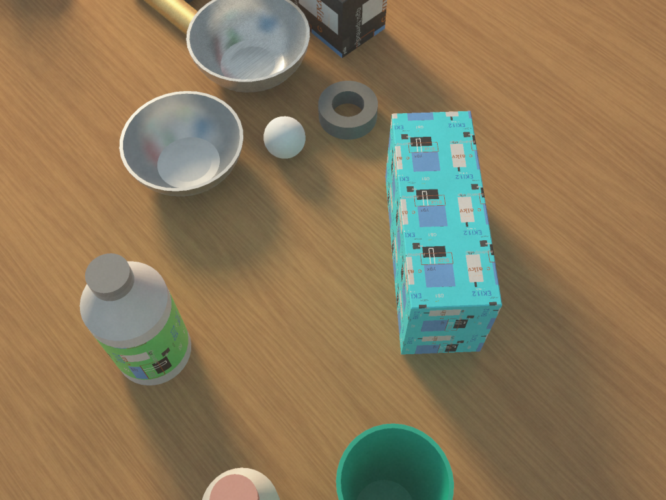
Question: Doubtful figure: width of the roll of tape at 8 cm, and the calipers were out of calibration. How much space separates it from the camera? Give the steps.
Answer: Actual span ~ 5.7 cm
Endpoints: (319, 110), (377, 110)
Apparent span = 377 - 319 = 58 px
Focal length ~ 740 px
Depth = focal length * actual span / apparent span = 740 * 5.7 / 58 = 72.7 cm
